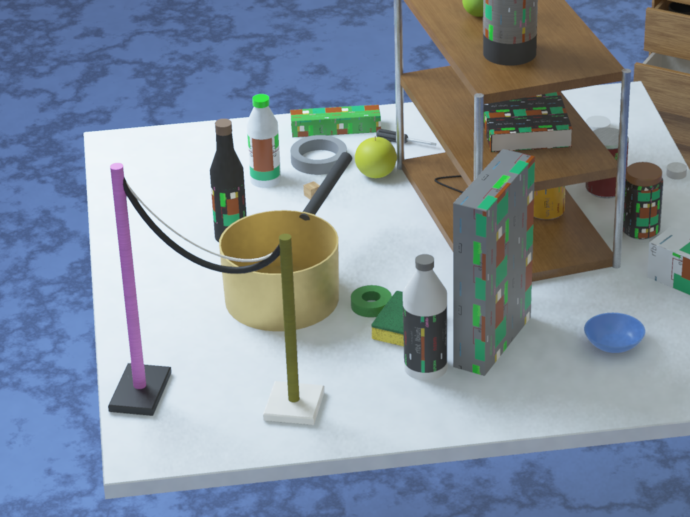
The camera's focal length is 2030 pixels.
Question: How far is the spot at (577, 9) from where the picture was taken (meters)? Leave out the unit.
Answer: 6.28

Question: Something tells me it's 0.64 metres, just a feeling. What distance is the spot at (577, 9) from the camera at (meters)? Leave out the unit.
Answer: 6.28

